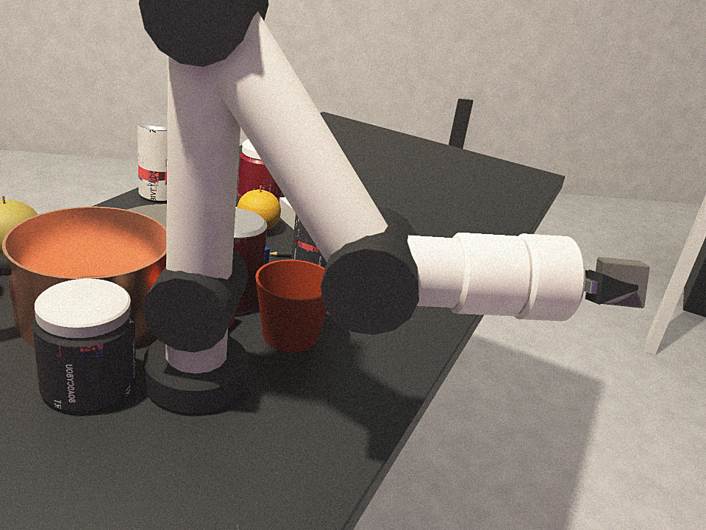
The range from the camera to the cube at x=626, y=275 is 57.3 cm.
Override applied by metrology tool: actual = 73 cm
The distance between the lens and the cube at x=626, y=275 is 73 cm.
